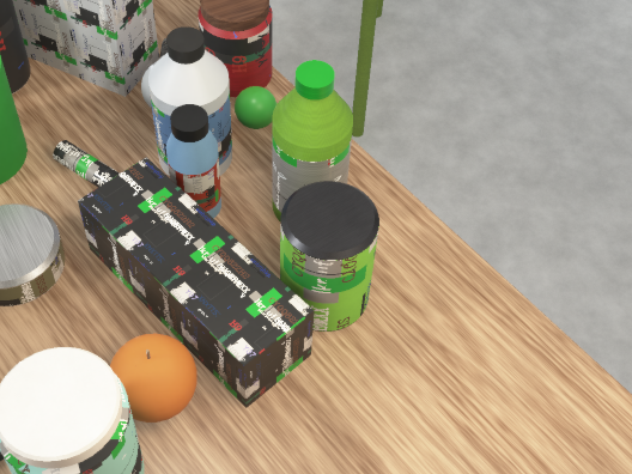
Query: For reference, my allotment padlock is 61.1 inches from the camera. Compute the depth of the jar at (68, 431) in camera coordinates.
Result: 24.1 inches
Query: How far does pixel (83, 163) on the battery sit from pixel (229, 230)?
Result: 5.7 inches
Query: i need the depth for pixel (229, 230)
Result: 33.9 inches
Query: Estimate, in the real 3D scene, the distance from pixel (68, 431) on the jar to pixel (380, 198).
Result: 15 inches
